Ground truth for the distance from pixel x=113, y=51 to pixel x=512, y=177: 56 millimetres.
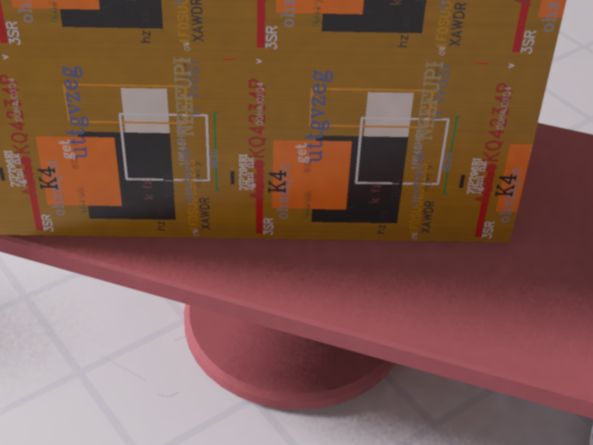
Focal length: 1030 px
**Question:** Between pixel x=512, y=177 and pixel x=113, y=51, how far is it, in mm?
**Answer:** 56 millimetres

